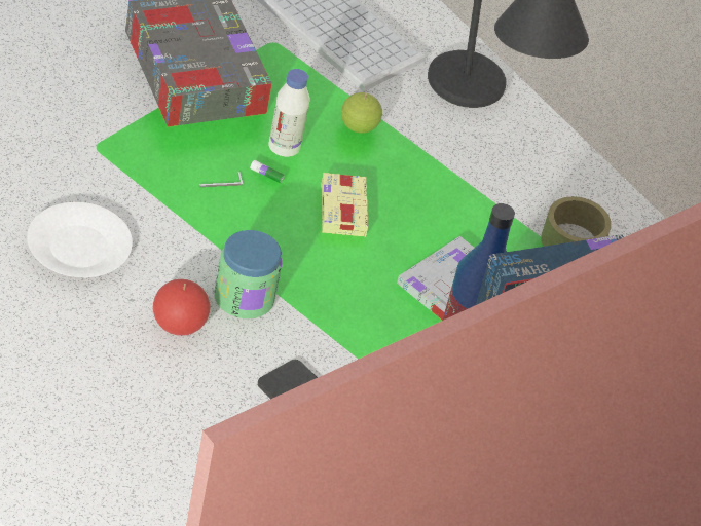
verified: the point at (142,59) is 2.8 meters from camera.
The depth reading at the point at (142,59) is 2.8 meters.
